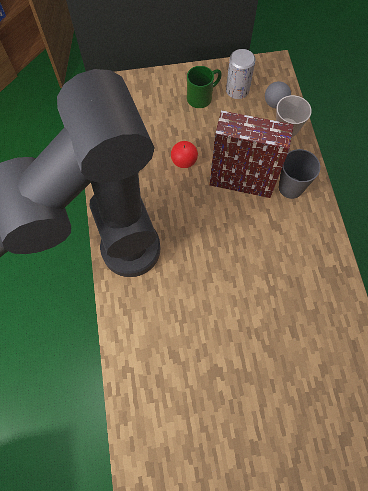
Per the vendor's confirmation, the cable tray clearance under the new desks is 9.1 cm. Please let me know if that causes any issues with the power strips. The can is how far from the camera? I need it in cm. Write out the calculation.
Physical size ≈ 12.8 cm
Endpoints: (234, 98), (244, 49)
Size in pixels = √((244 − 234)² + (98 − 49)²) = 50 px
Focal length ≈ 450 px
Distance = focal length × physical size / size in pixels = 450 × 12.8 / 50 = 115.2 cm
